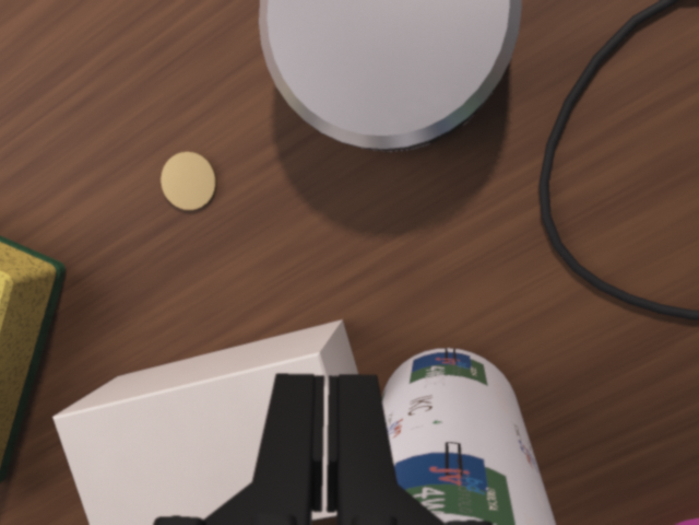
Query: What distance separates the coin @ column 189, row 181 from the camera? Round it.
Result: 25 centimetres
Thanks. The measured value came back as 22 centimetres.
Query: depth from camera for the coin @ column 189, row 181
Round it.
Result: 22 centimetres
